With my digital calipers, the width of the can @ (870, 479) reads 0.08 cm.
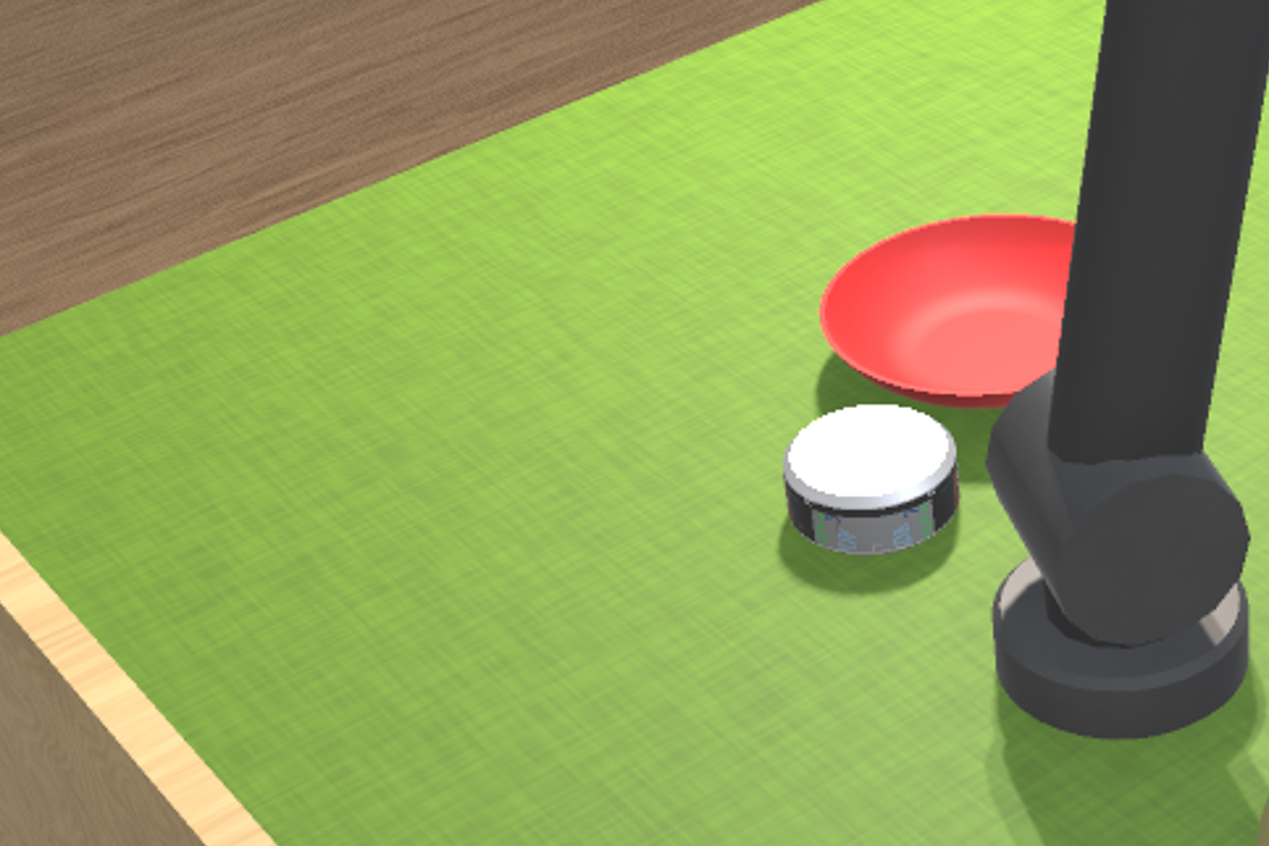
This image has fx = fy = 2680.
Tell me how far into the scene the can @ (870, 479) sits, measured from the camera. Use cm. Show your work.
0.08 cm can't be right, so I'll go by the picture.
True size ≈ 8.3 cm
Endpoints: (784, 479), (957, 479)
Size in the image = 957 - 784 = 173 px
Distance = focal length × true size / size in the image = 2680 × 8.3 / 173 = 128.6 cm
